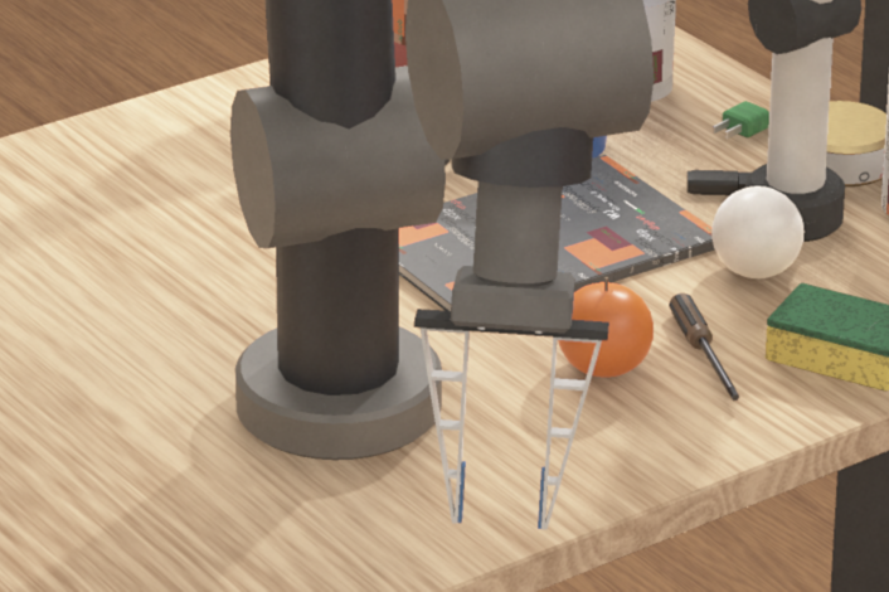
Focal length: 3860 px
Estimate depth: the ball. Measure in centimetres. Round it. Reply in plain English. Roughly 277 cm from the viewpoint.
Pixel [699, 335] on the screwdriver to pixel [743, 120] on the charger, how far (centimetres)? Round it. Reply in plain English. I'd say 34 cm.
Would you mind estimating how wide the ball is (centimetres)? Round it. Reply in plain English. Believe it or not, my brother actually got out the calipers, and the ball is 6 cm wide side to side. 6 cm
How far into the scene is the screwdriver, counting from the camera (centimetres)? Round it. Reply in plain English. That's 252 cm.
